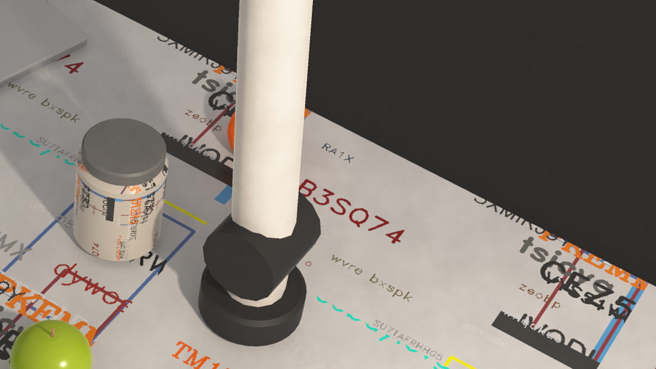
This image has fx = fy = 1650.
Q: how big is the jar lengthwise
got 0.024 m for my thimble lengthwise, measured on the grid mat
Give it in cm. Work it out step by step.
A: Depth ≈ 149.2 cm
Edges: (112, 260), (127, 118)
Span in pixels = sqrt((127 - 112)^2 + (260 - 118)^2) = 143 px
Physical span = depth * span in pixels / focal length = 149.2 * 143 / 1650 = 12.9 cm
